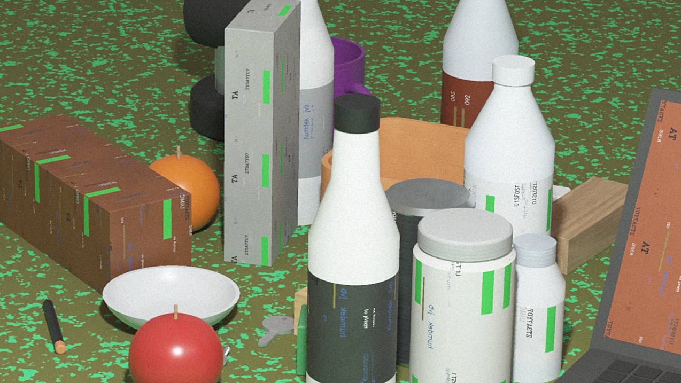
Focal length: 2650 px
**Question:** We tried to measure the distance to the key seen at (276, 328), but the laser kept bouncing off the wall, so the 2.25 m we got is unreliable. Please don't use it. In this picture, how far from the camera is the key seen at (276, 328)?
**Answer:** 1.92 m

